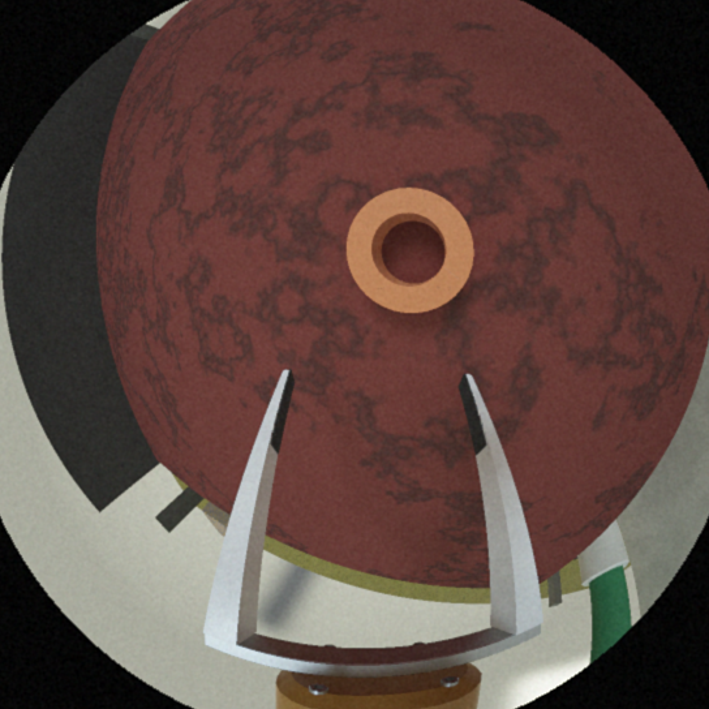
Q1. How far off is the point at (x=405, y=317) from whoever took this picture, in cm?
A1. 12.2 centimeters

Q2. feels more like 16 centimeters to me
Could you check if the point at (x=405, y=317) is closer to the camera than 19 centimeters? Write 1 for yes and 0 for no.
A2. 1

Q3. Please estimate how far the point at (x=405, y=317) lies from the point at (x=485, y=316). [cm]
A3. 4.1 centimeters

